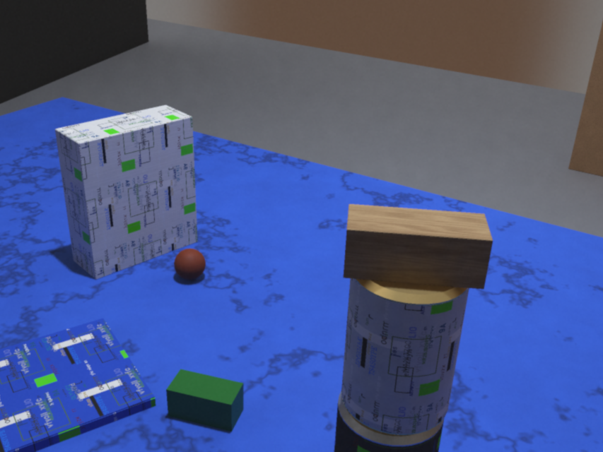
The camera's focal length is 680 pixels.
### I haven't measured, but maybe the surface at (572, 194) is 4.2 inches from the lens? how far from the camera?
125.5 inches

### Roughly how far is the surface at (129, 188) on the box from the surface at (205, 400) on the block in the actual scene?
12.8 inches

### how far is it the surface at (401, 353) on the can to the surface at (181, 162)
21.7 inches

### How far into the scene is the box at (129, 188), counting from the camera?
33.5 inches

